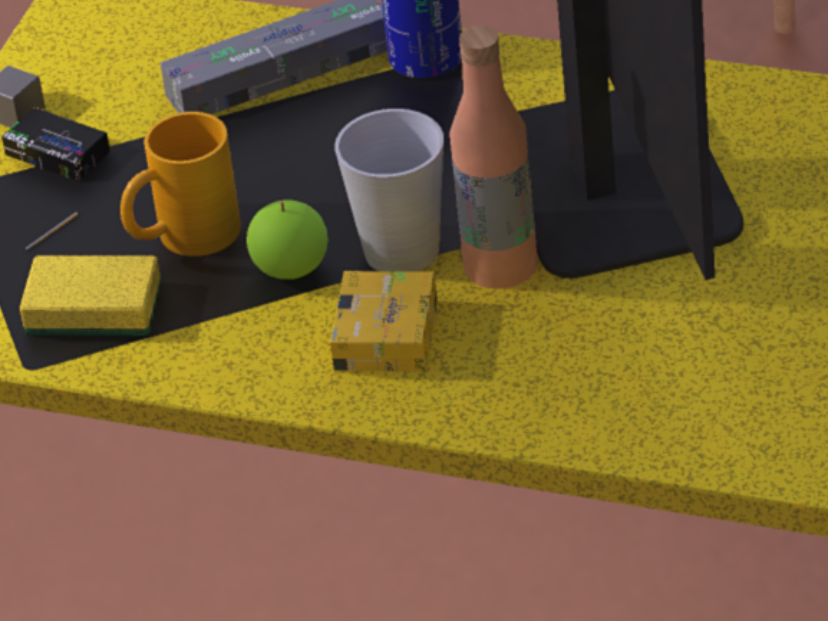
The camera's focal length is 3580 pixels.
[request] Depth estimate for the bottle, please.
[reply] 281 centimetres
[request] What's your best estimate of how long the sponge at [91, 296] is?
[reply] 11 centimetres
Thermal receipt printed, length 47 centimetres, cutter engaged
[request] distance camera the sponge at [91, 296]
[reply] 286 centimetres
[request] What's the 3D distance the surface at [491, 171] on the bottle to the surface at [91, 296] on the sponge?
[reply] 34 centimetres
